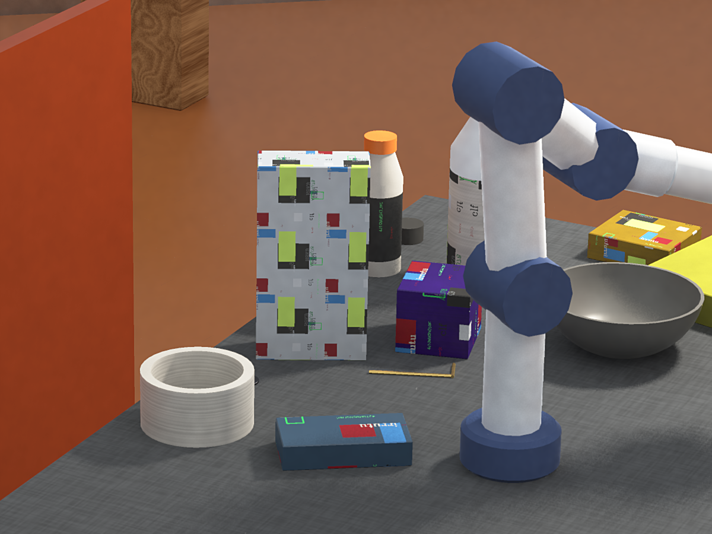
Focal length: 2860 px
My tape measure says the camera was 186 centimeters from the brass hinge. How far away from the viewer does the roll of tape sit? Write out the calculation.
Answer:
Real span ≈ 9.2 cm
Edges: (140, 397), (253, 397)
Span in the image = 253 − 140 = 113 px
Distance = focal length × real span / span in the image = 2860 × 9.2 / 113 = 232.8 cm
